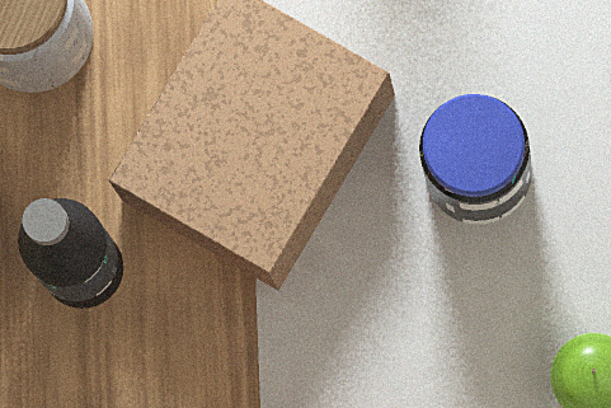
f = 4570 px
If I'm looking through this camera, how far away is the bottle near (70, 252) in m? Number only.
3.18
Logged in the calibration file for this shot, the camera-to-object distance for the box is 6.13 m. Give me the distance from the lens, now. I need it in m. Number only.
6.13
